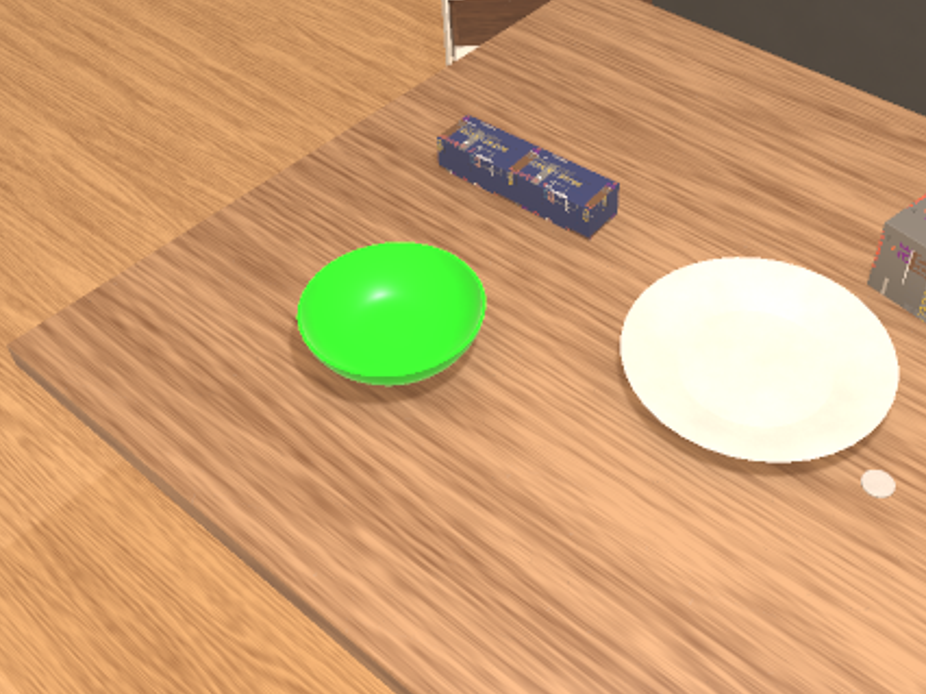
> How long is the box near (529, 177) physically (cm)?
19 cm
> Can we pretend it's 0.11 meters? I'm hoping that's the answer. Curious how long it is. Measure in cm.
19 cm
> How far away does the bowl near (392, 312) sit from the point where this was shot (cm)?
97.6 cm
